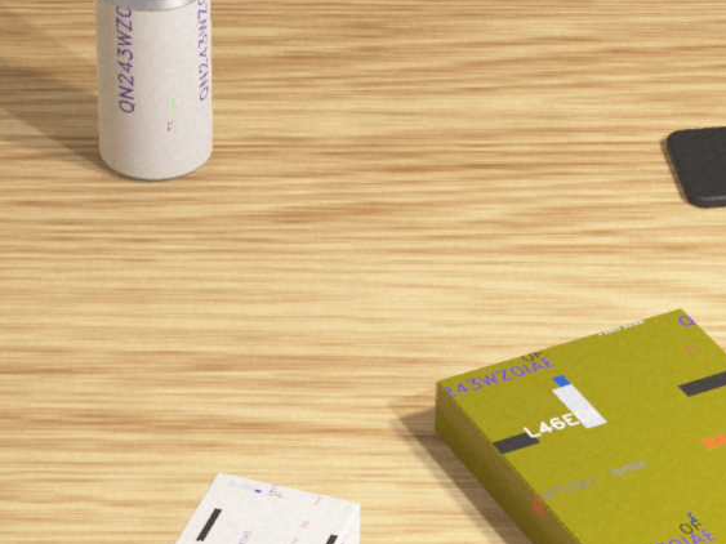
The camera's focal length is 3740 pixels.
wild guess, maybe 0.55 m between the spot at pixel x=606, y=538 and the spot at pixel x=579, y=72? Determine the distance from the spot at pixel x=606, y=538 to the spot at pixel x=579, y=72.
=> They're about 0.49 m apart.
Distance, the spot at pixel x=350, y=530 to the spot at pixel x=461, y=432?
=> About 0.34 m apart.
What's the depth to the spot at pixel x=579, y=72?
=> 2.28 m.
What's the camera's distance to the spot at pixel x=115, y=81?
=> That's 2.14 m.
